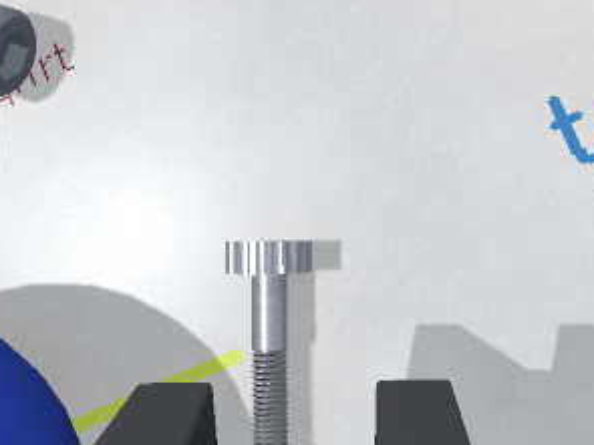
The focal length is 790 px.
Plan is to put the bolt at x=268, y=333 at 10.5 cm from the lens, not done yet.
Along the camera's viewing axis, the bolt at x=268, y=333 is 13.2 cm out.
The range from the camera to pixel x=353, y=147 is 14 cm.
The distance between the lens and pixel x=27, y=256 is 15.1 cm.
